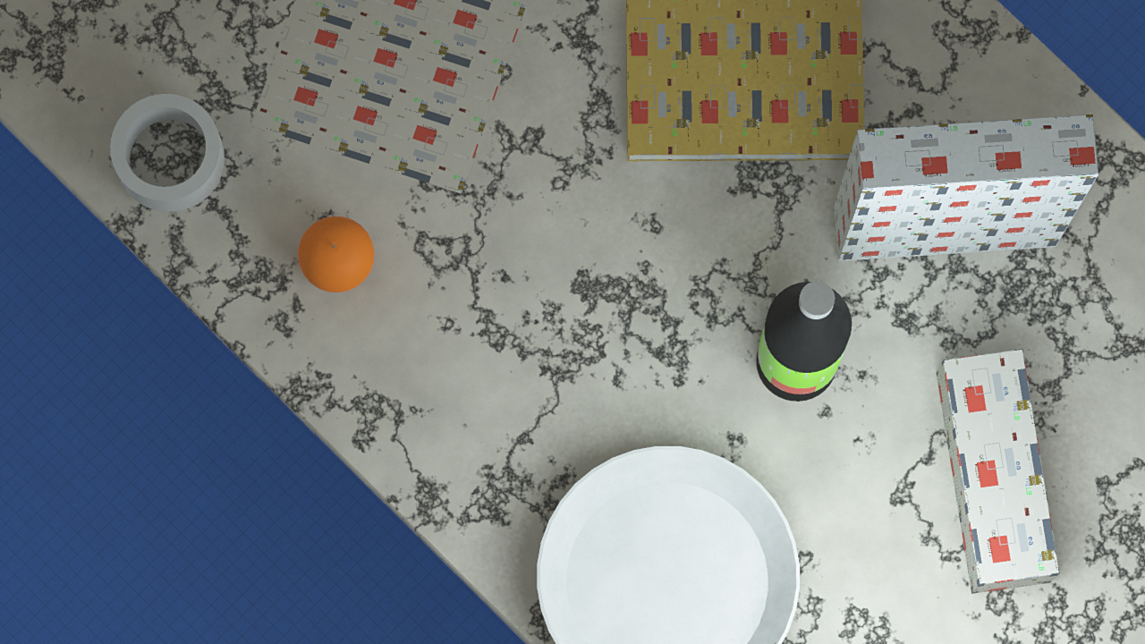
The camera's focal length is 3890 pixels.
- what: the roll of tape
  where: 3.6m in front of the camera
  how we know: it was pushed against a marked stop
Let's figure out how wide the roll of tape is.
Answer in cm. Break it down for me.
Depth ≈ 360.0 cm (your figure)
Edges: (118, 174), (217, 131)
Size in the image = √((217 - 118)² + (174 - 131)²) = 108 px
Actual size = depth × size in the image / focal length = 360.0 × 108 / 3890 = 10.0 cm
